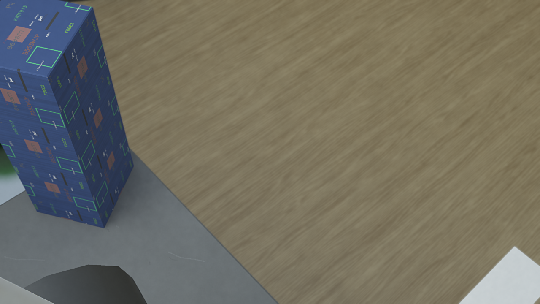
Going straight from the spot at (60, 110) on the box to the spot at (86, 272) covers 15 cm.
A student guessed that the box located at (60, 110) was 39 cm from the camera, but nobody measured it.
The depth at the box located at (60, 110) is 42.7 cm.
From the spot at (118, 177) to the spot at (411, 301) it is 107.6 cm.
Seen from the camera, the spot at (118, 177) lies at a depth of 56.3 cm.
